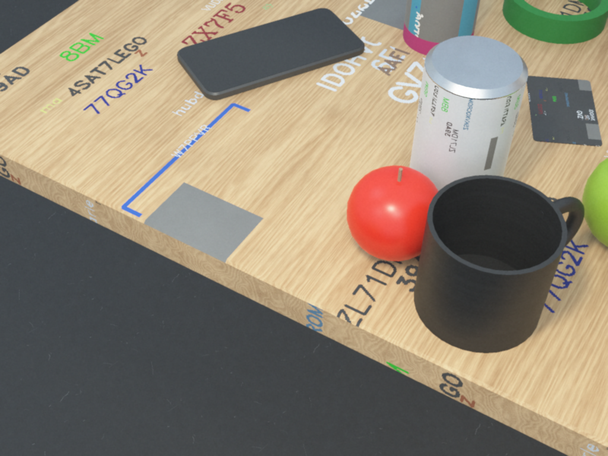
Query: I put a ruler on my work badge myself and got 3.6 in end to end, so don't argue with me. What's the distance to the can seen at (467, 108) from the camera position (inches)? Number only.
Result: 21.6
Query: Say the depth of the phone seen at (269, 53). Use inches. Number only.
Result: 29.8
